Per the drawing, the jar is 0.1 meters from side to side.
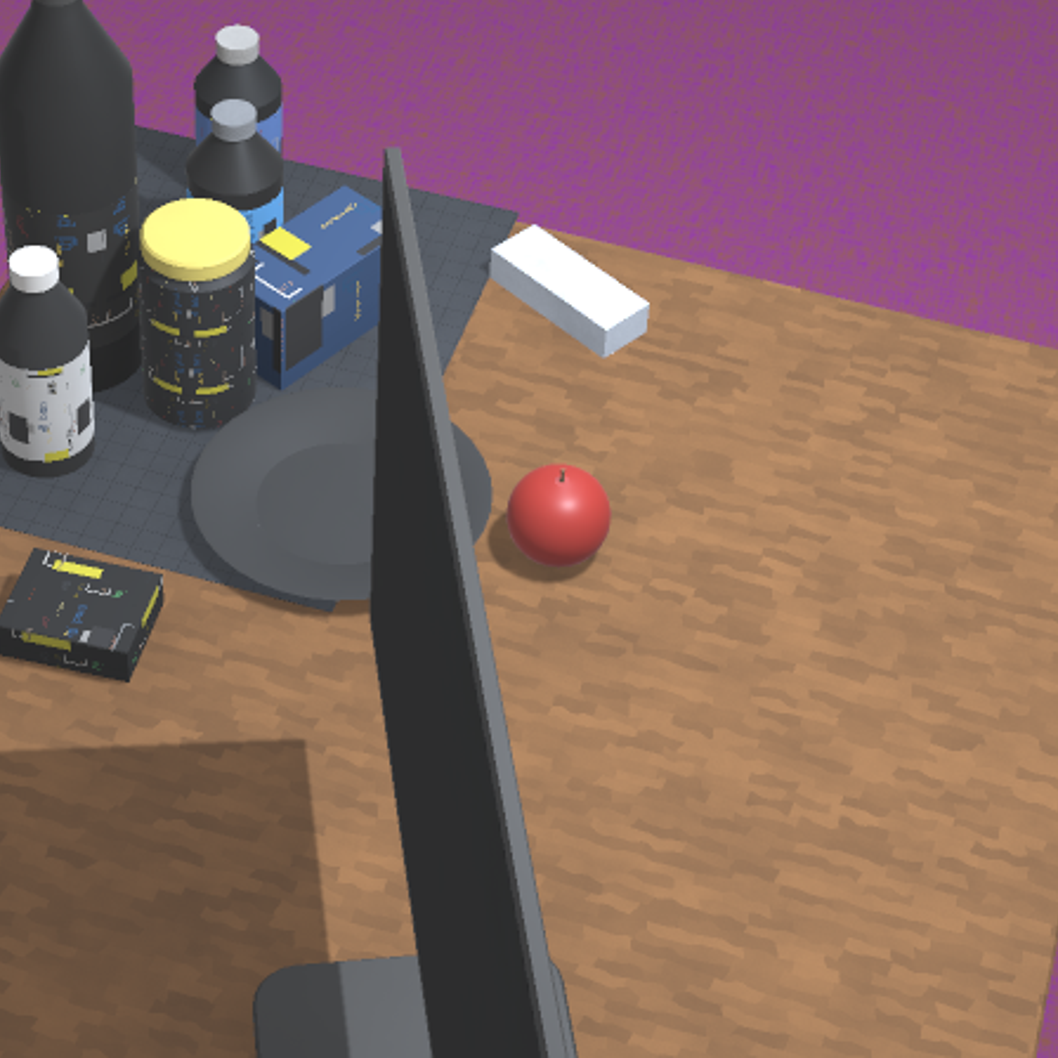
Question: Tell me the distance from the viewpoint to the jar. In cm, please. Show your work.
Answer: Real size = 10.0 cm (from the question)
Endpoints: (140, 312), (253, 312)
Size in the image = 253 - 140 = 113 px
Focal length ~ 2680 px
Depth = focal length * real size / size in the image = 2680 * 10.0 / 113 = 237.2 cm
